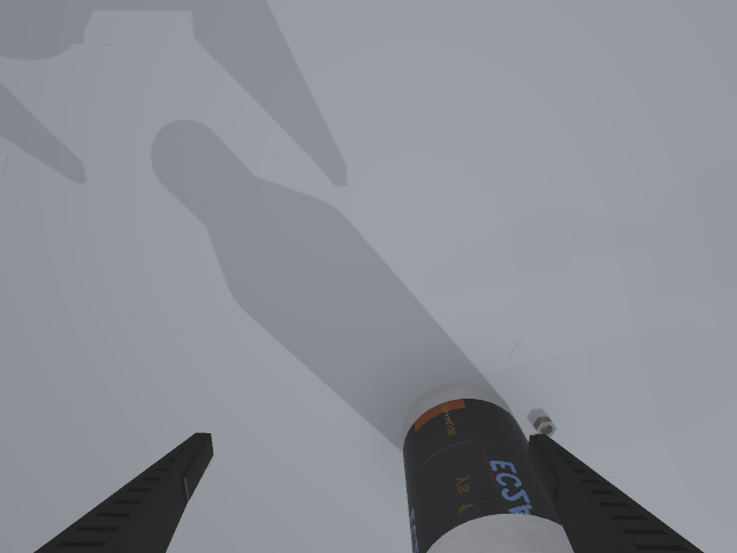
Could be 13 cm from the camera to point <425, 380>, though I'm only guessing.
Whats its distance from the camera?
21.6 cm.
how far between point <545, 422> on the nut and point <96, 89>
27.3 cm.
